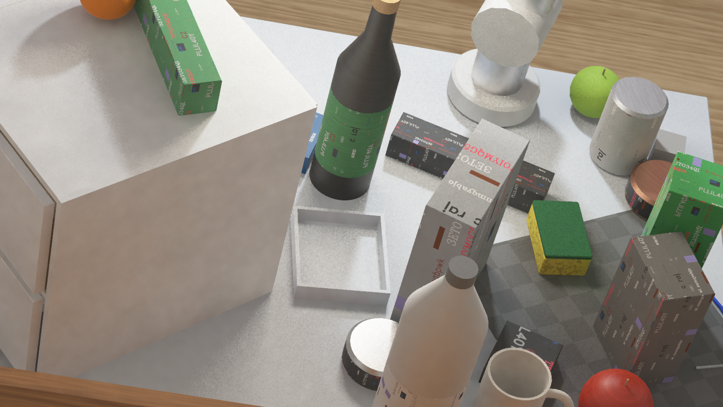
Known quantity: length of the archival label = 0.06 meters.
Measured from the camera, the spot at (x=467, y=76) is 2.6 meters away.
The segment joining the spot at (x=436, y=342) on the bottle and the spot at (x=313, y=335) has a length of 0.32 meters.
